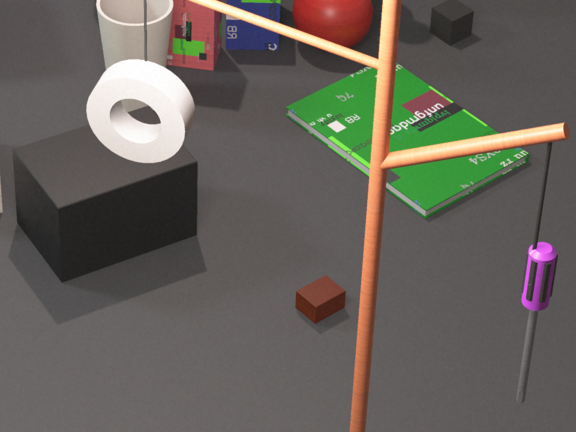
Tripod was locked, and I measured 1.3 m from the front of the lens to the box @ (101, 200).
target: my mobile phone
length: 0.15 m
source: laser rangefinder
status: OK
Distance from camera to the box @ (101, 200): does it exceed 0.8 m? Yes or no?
yes

